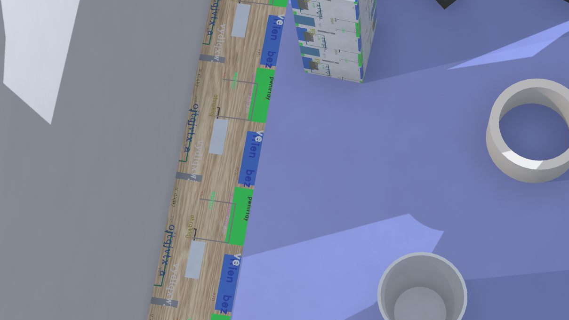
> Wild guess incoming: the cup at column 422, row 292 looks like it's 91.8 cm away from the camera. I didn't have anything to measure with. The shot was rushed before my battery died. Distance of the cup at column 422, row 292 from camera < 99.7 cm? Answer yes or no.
no
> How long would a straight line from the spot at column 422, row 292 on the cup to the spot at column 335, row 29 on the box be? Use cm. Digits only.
27.2
